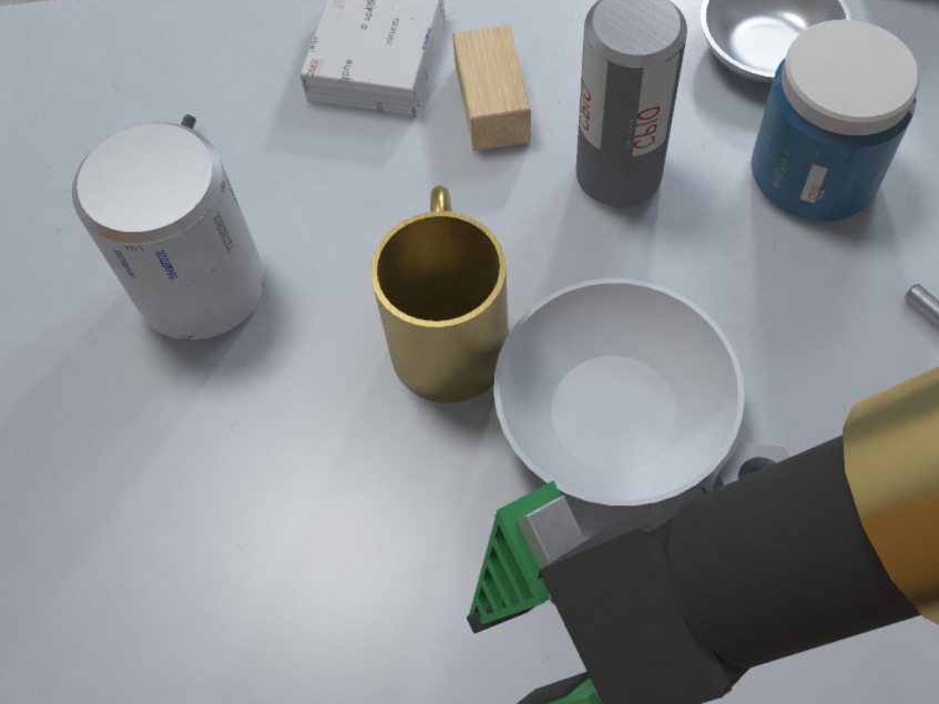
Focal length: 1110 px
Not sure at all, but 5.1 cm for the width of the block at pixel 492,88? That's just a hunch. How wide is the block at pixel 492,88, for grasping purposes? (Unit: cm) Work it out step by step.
Depth ≈ 67.7 cm
Endpoints: (462, 93), (522, 81)
Apparent size = √((522 − 462)² + (93 − 81)²) = 61 px
Real size = depth × apparent size ÷ focal length = 67.7 × 61 ÷ 1110 = 3.7 cm
